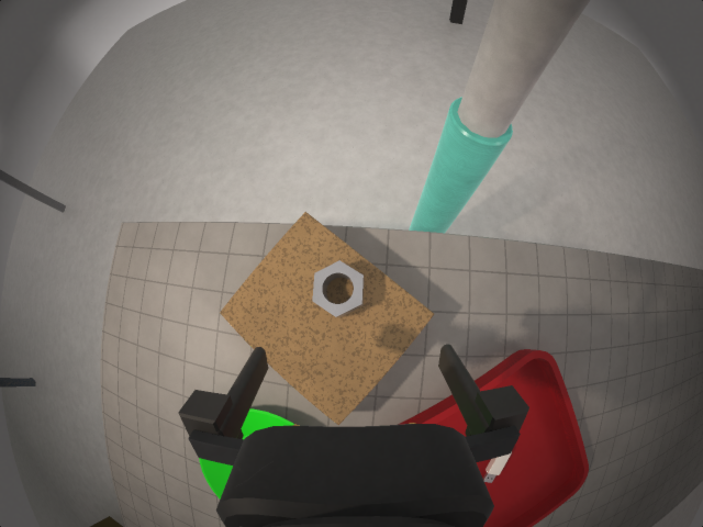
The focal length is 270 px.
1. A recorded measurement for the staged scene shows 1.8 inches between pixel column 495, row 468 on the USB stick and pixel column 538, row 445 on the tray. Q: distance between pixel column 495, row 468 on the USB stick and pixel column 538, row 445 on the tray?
1.8 inches
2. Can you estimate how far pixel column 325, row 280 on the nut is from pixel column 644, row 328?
13.2 inches
